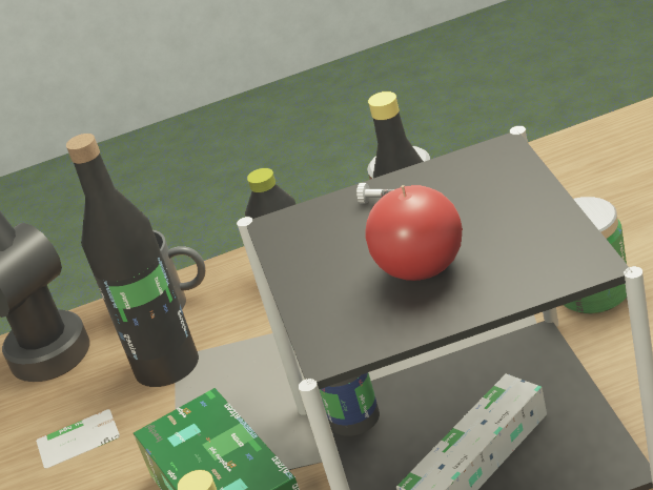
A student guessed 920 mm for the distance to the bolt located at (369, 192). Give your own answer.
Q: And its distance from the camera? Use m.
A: Around 1.273 m.
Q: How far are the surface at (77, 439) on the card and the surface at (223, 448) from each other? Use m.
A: Estimated: 0.236 m.
